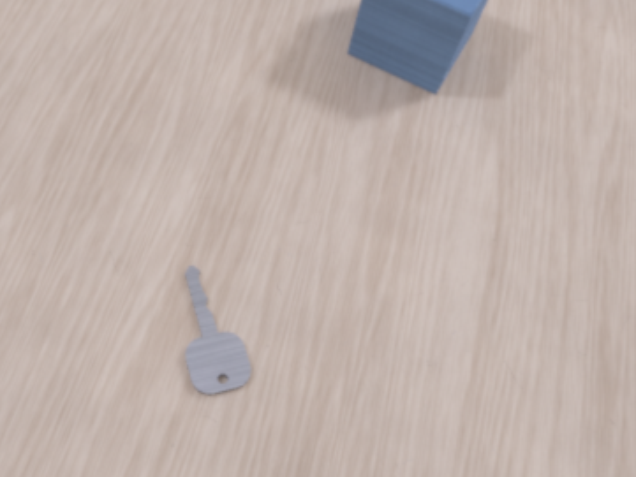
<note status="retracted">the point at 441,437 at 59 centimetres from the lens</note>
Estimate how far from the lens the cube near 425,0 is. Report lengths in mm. 307
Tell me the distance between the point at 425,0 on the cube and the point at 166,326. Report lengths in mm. 179
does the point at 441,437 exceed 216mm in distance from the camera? Yes
